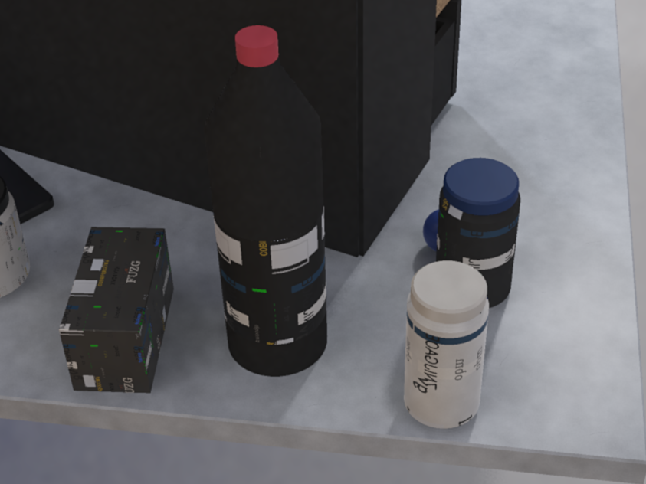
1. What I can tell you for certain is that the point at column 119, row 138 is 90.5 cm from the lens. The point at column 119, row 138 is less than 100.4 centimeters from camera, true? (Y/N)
Y
